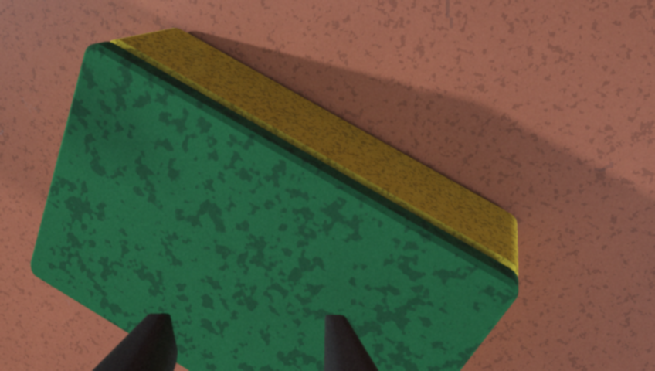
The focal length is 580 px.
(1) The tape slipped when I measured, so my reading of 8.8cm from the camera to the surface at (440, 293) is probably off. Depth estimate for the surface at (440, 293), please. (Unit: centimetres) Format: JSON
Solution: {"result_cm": 11.5}
